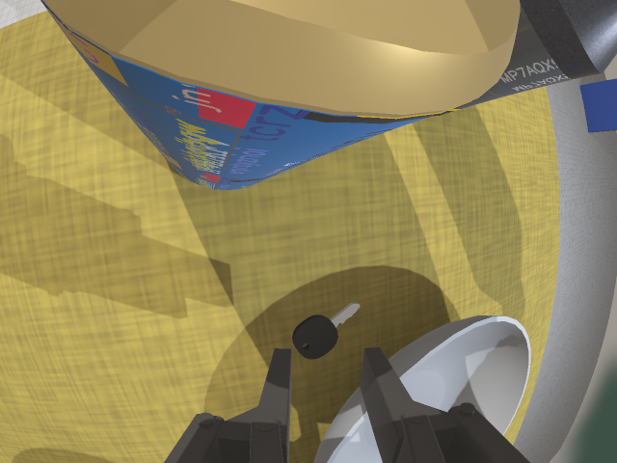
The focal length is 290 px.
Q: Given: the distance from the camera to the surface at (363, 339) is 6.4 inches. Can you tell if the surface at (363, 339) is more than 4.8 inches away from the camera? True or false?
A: True.
